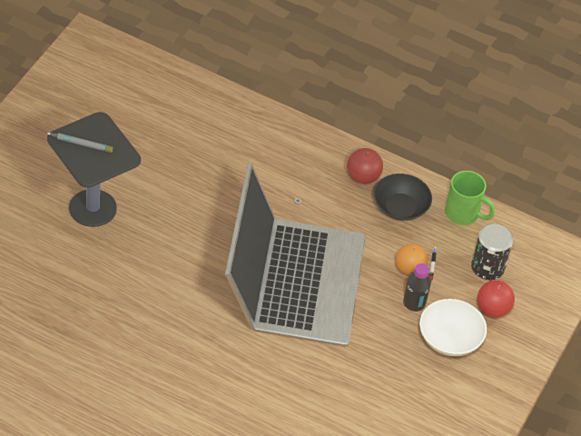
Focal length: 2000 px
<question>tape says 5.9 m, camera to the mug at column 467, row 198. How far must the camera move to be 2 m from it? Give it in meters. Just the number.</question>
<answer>3.9</answer>
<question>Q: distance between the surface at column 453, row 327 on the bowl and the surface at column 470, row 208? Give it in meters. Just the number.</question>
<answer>0.4</answer>
